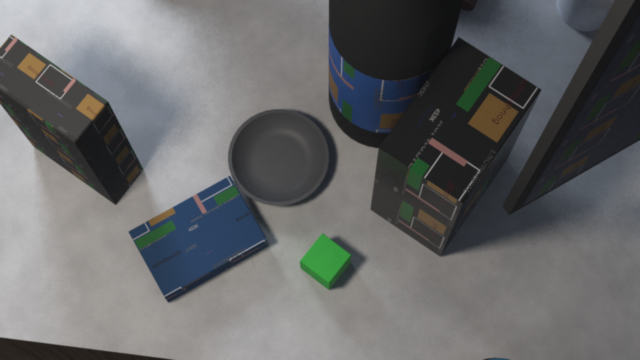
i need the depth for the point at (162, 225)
0.939 m

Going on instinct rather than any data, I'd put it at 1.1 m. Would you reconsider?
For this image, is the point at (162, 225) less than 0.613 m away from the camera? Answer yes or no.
No

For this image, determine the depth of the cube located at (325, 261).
0.923 m

